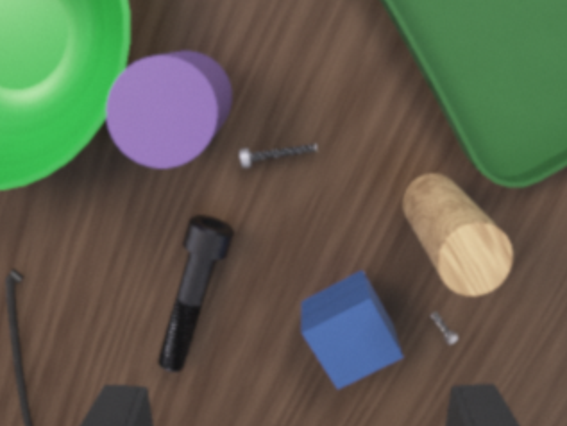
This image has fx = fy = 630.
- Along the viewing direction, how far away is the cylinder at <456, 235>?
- 245mm.
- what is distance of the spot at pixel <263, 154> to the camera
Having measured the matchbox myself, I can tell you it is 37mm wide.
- 322mm.
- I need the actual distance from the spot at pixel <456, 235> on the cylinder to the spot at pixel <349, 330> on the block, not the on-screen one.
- 92mm.
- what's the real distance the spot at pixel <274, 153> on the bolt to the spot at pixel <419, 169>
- 77mm.
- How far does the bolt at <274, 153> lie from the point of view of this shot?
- 322mm.
